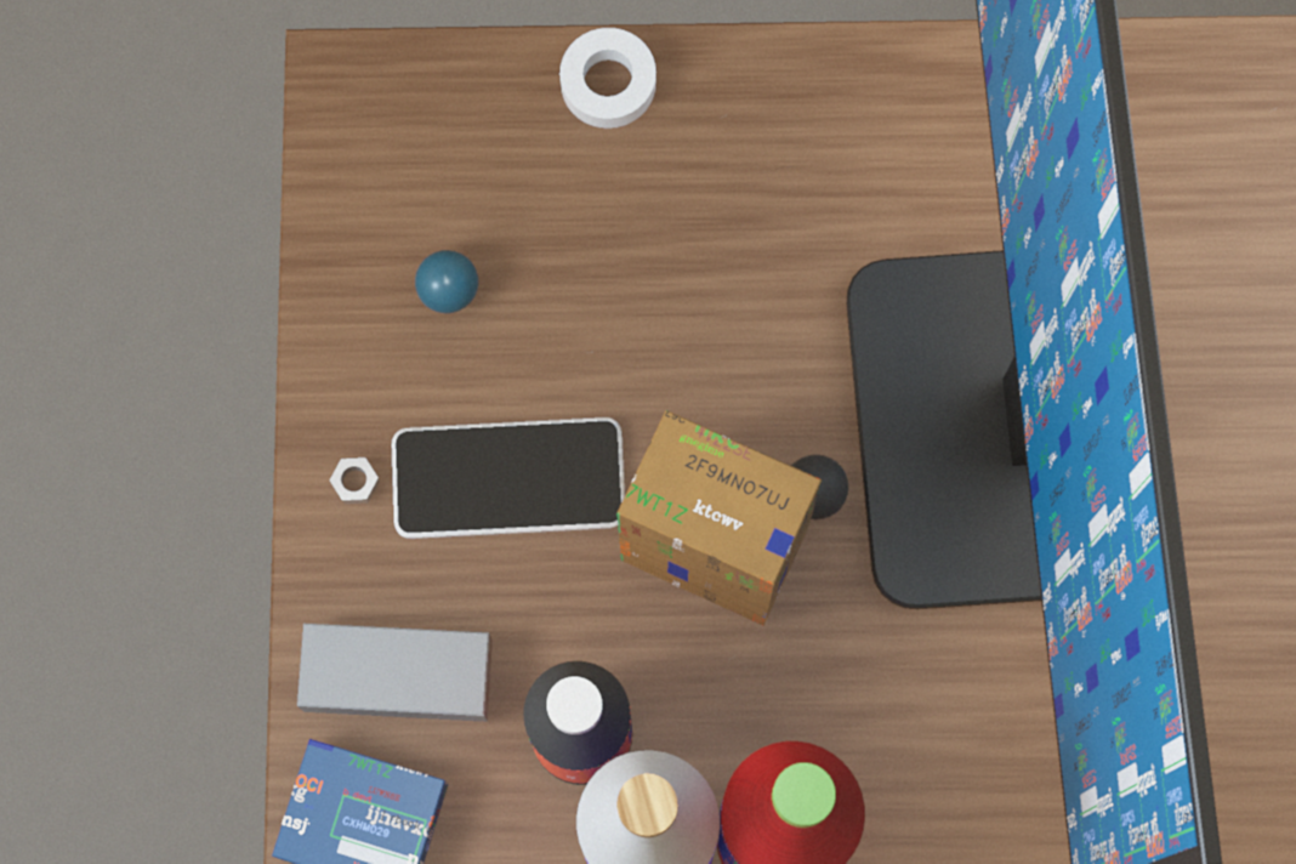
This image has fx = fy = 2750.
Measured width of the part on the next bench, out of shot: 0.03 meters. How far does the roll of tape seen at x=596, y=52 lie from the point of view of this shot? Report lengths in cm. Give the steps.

True size: about 5.9 cm
Opposite edges: (561, 77), (654, 77)
Apparent size = 654 - 561 = 93 px
Distance from the camera = focal length * true size / apparent size = 2750 * 5.9 / 93 = 174.5 cm
